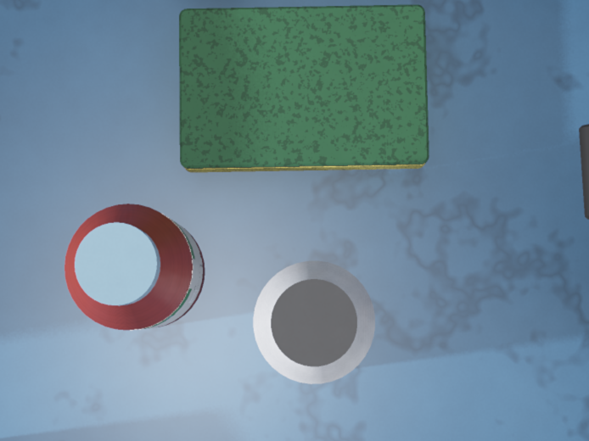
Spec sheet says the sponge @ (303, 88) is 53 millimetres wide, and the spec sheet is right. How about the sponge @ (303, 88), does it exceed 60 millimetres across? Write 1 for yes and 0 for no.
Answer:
0
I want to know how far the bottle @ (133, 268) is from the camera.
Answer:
436 millimetres
